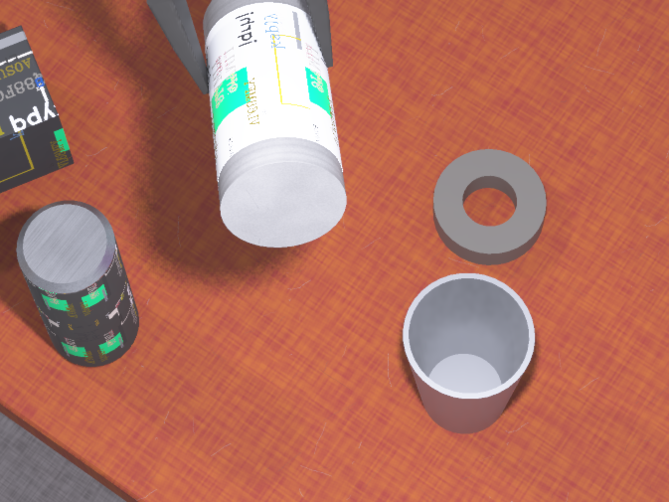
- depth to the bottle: 100cm
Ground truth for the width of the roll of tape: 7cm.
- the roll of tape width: 7cm
